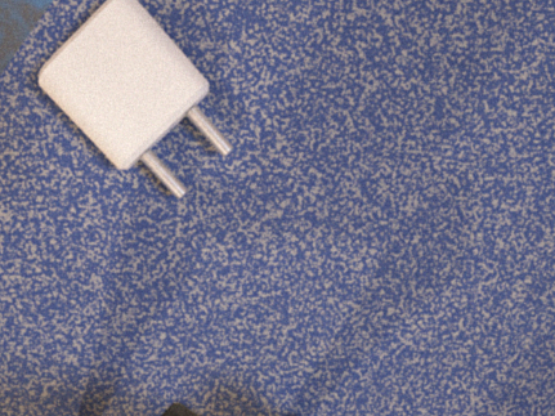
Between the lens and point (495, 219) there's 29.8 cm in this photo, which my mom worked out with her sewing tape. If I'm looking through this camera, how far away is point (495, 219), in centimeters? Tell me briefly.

It's 29.8 cm, as stated.

